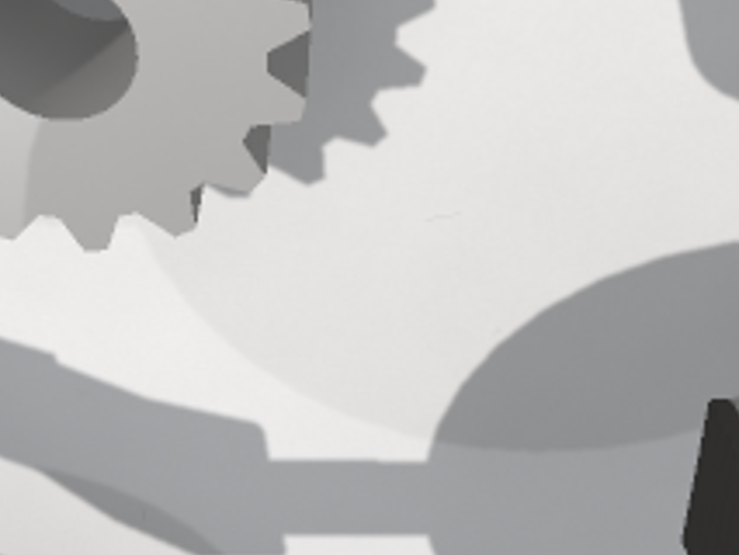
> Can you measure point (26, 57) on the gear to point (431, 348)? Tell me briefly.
Around 0.062 metres, point to point.
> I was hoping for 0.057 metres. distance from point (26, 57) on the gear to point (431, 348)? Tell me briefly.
Somewhere around 0.062 metres.
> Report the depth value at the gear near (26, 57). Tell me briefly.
0.091 metres from the camera.
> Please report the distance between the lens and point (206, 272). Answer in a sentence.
Point (206, 272) sits about 0.123 metres away.
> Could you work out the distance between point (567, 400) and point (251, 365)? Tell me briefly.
roughly 0.04 metres
